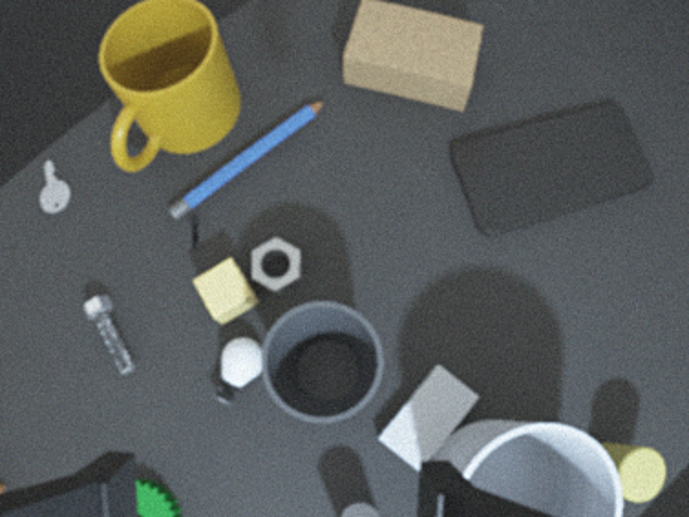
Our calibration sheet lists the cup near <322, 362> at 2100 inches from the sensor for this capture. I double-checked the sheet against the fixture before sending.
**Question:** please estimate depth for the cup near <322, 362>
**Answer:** Roughly 15.5 inches. The 2100 inches figure must have the wrong number or unit.

